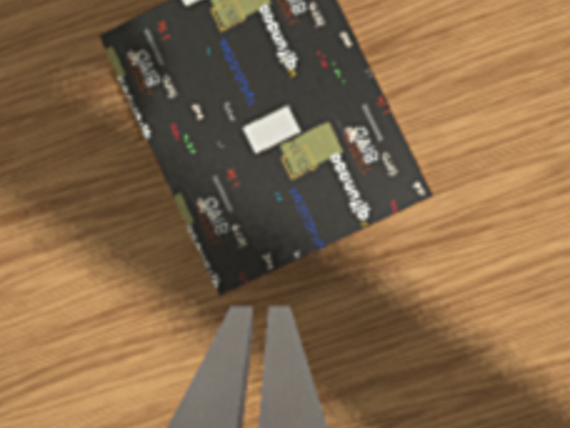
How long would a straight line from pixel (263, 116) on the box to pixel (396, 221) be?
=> Straight-line distance, pixel (263, 116) on the box to pixel (396, 221): 8.6cm.
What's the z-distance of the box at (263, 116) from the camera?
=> The camera depth at the box at (263, 116) is 27.8cm.
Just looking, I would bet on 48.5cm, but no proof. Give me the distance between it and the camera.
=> The box at (263, 116) is at a depth of 27.8cm.
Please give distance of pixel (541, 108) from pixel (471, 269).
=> Going straight from pixel (541, 108) to pixel (471, 269) covers 8.3cm.
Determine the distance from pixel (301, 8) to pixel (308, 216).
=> Measured in 3D, the distance from pixel (301, 8) to pixel (308, 216) is 8.9cm.
